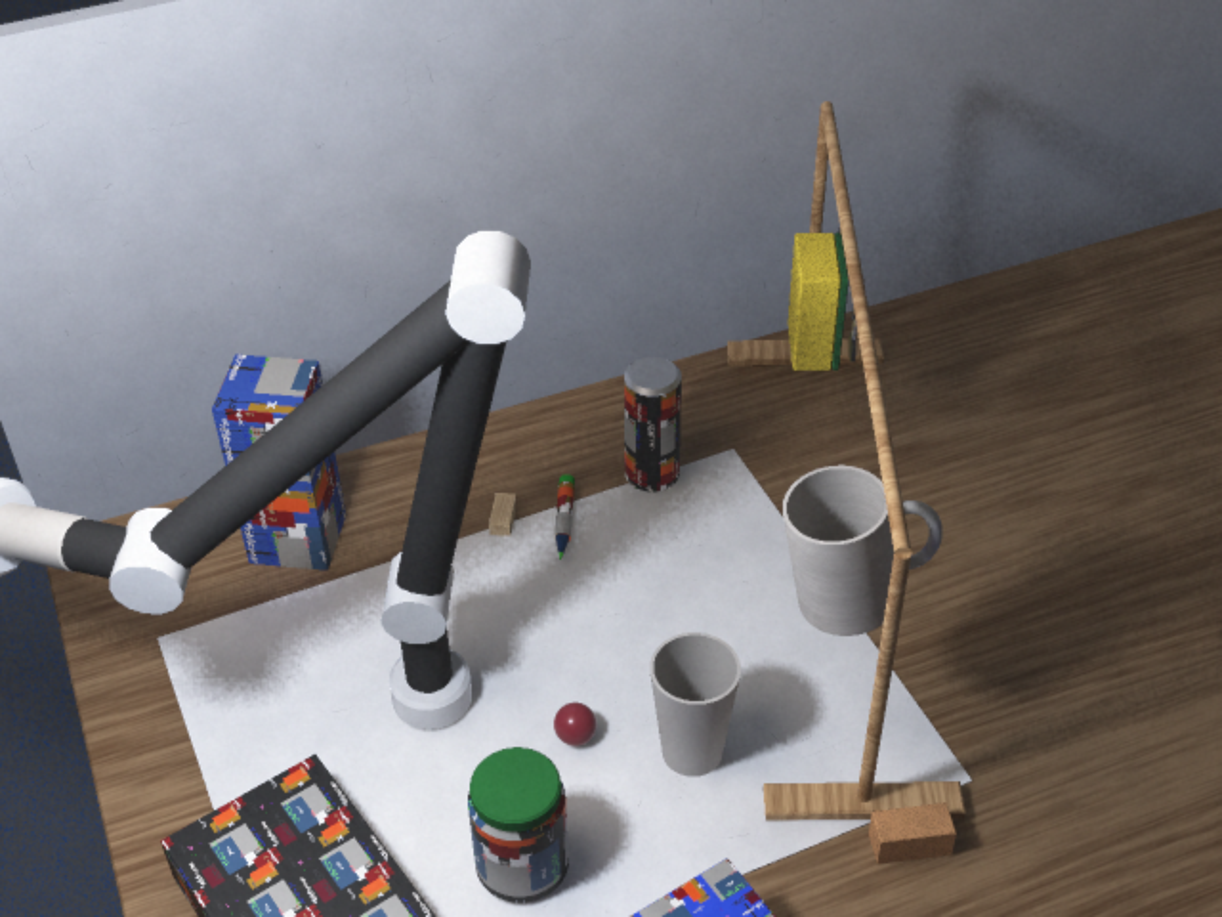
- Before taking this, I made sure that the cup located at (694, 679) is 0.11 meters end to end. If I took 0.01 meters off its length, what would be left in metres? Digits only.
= 0.1
